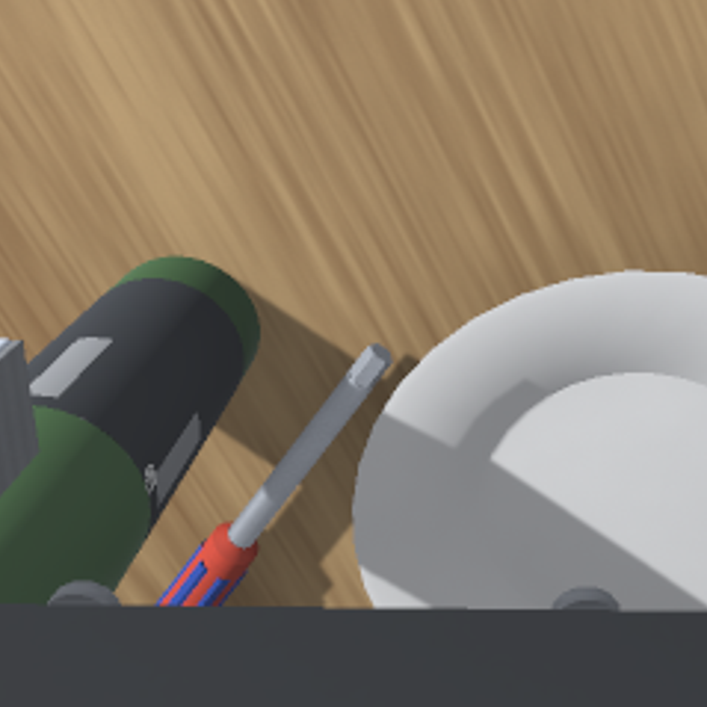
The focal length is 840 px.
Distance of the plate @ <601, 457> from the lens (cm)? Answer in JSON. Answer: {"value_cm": 25}
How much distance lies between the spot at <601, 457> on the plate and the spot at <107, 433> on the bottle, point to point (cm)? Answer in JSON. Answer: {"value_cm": 13.8}
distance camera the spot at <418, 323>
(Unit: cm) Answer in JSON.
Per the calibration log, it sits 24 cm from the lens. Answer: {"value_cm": 24}
